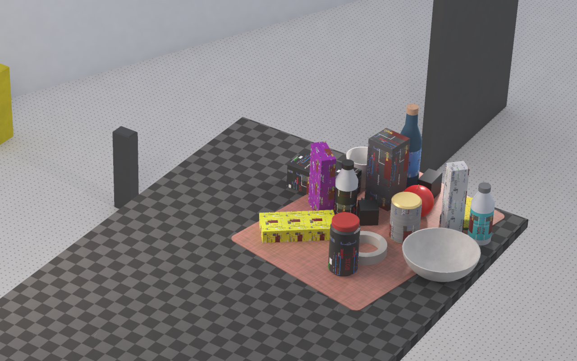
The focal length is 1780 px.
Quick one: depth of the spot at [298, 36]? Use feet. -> 23.1ft
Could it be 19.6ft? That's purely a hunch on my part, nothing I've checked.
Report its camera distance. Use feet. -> 23.1ft
